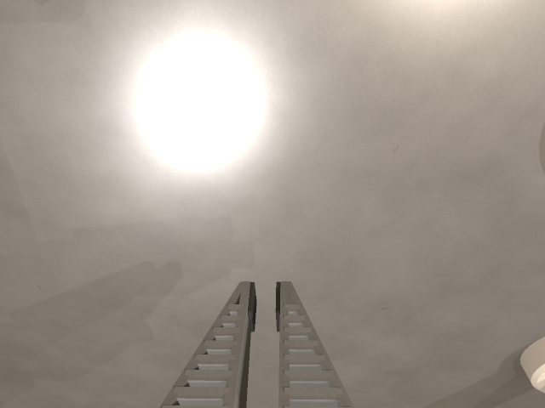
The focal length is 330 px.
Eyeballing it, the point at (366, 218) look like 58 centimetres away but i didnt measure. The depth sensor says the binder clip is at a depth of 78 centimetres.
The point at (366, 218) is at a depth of 20 centimetres.
